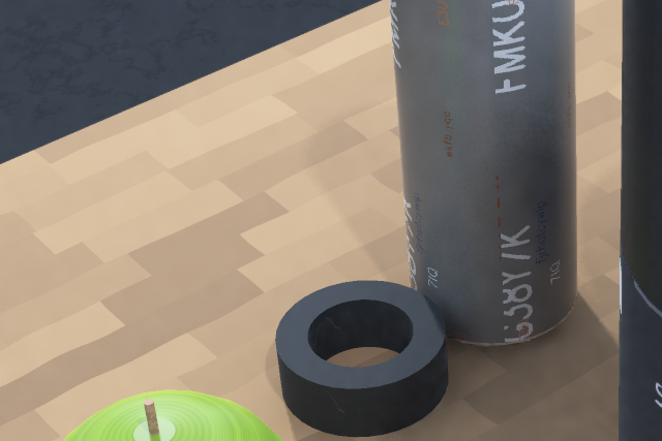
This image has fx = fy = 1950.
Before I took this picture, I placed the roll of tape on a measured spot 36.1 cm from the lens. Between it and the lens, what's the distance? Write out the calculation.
Distance = 36.1 cm, as given
There's nothing to calculate: the depth is 36.1 cm.
